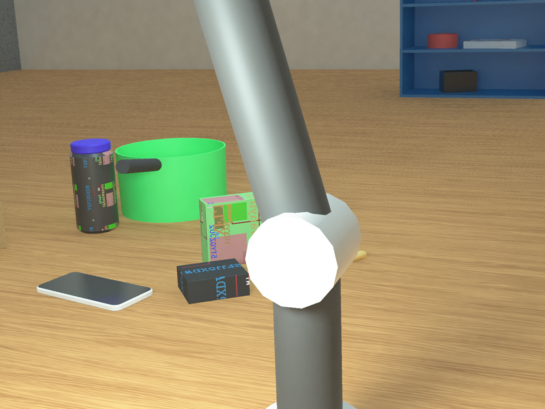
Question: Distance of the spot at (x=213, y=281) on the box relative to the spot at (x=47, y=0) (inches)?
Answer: 162.4 in

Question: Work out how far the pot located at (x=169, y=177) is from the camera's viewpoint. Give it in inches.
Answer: 54.2 in

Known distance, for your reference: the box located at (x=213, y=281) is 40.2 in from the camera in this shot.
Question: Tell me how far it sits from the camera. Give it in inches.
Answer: 40.2 in

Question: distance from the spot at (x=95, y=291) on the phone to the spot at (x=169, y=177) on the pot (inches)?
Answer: 14.3 in

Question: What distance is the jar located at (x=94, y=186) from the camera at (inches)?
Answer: 52 in

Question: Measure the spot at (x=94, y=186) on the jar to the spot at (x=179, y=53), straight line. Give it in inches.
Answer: 129.1 in

